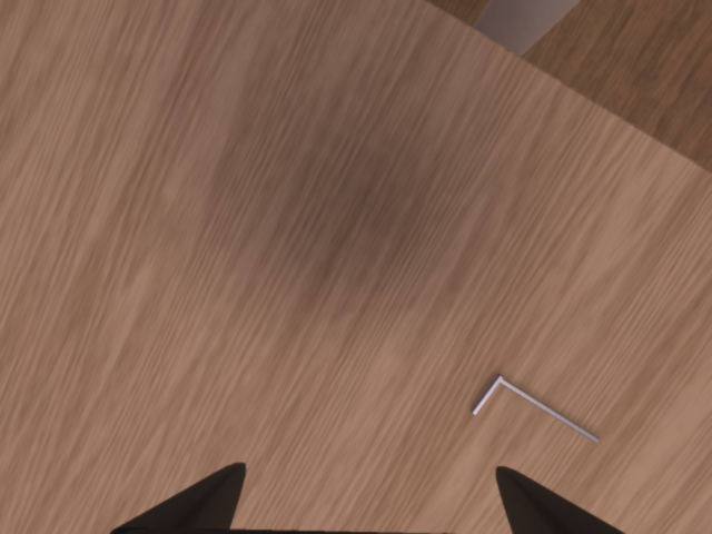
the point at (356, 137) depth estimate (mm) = 205
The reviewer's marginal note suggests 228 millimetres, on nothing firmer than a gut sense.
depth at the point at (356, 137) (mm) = 205
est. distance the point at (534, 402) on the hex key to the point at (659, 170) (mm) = 148
